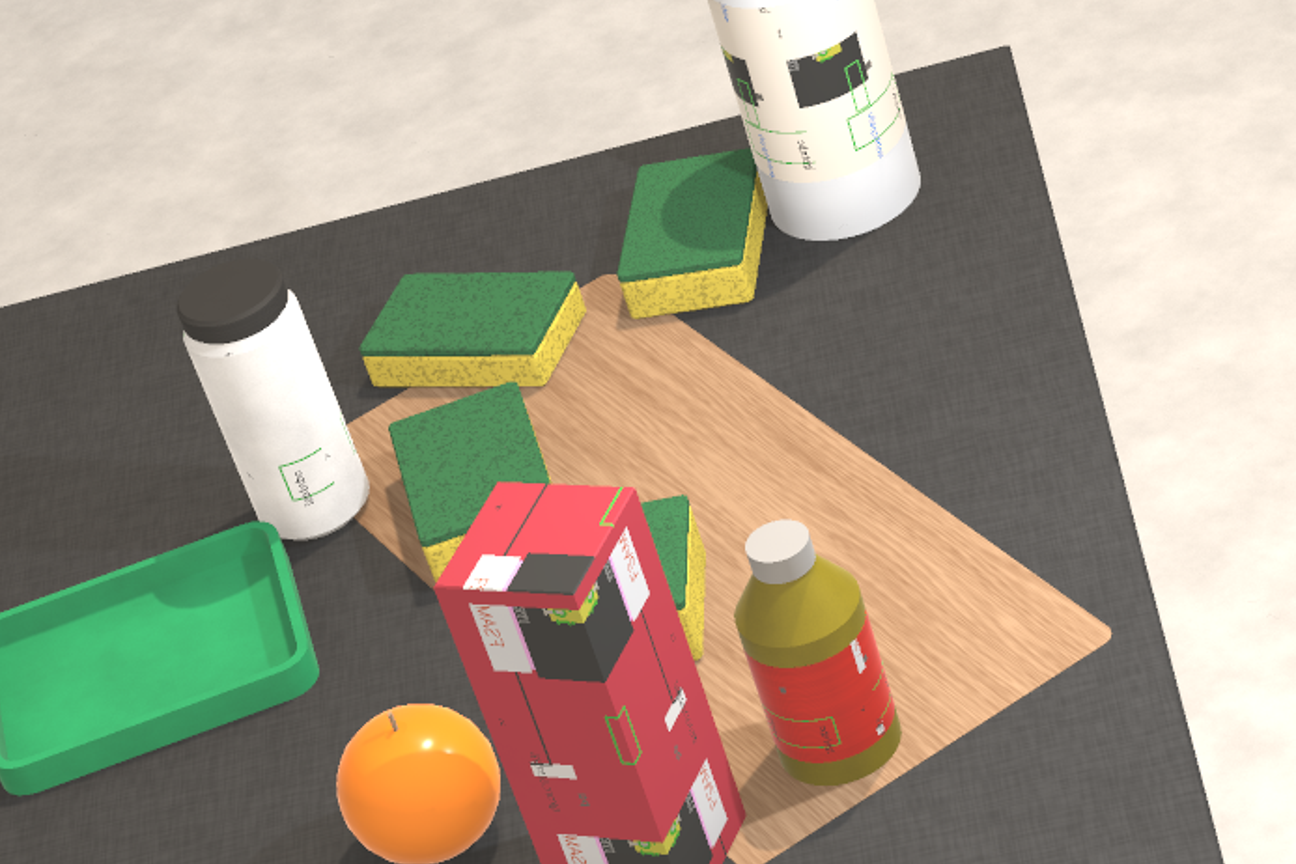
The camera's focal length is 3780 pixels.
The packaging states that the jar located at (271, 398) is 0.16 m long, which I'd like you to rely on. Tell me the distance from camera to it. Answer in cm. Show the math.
Real span ≈ 16.0 cm (as stated)
Endpoints: (218, 265), (326, 535)
Apparent span = sqrt((326 - 218)^2 + (535 - 265)^2) = 291 px
Distance = focal length * real span / apparent span = 3780 * 16.0 / 291 = 207.8 cm
